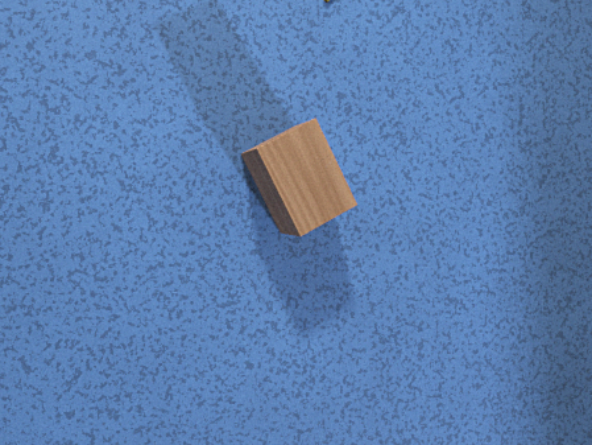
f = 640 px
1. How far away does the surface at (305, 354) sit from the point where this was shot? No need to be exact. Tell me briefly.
The camera is 0.43 metres from the surface at (305, 354).
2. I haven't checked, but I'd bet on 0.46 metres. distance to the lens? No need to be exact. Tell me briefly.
0.43 metres, roughly.
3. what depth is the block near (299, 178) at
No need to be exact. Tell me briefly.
Maybe 0.38 metres.
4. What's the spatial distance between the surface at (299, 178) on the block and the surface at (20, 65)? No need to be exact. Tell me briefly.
They're about 0.18 metres apart.
